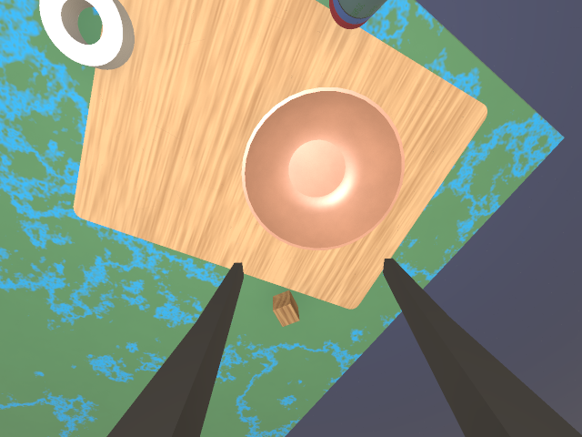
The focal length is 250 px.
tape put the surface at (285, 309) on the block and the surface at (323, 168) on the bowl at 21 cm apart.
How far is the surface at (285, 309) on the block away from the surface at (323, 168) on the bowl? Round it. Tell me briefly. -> That's given as 21 cm.
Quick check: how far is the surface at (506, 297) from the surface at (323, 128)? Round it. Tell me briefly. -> Straight line: 174 cm.
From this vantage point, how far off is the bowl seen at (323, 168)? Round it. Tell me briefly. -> That's 32 cm.
